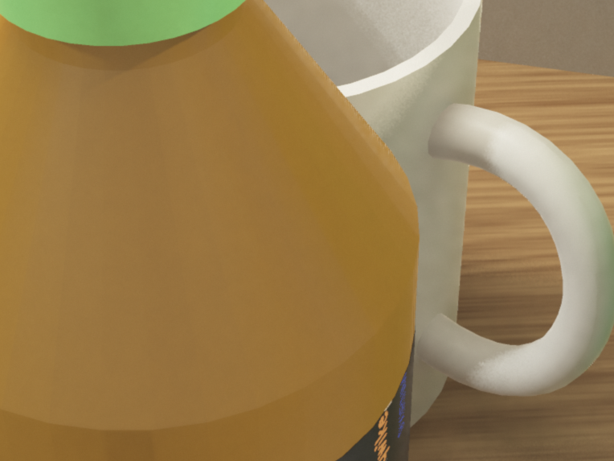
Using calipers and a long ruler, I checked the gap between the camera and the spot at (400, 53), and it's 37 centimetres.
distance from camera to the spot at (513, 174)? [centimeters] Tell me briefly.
Measured from the camera, the spot at (513, 174) is 30 centimetres away.
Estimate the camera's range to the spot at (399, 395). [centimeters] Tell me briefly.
The depth of the spot at (399, 395) is 23 centimetres.
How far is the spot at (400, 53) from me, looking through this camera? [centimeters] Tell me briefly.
Measured from the camera, the spot at (400, 53) is 37 centimetres away.
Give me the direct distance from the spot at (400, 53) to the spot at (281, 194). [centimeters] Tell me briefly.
Straight-line distance, the spot at (400, 53) to the spot at (281, 194): 18 centimetres.
